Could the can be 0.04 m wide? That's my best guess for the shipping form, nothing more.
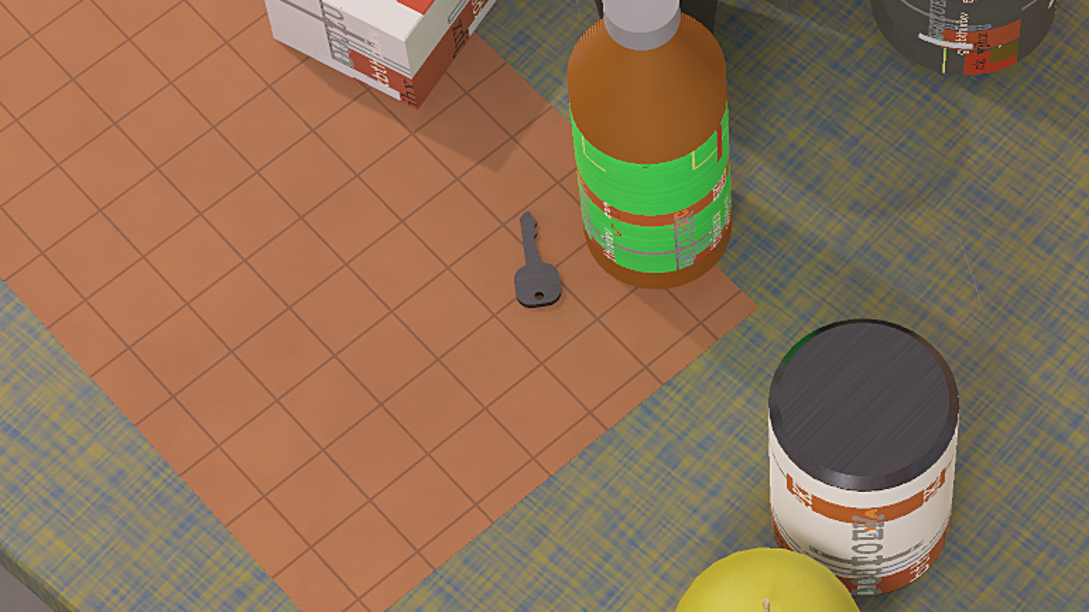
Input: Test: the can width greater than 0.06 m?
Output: yep
